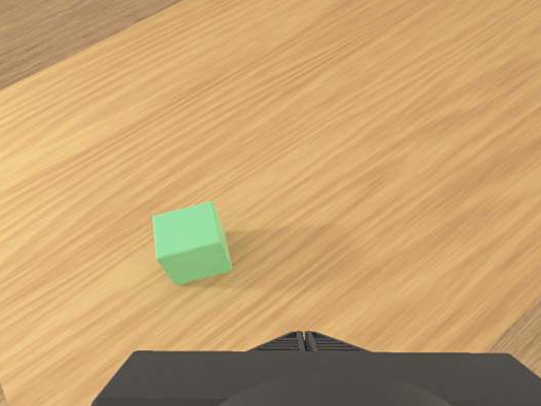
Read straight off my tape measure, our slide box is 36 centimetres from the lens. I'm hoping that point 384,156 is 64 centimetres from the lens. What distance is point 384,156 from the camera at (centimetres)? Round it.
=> 49
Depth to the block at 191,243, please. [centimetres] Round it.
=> 37
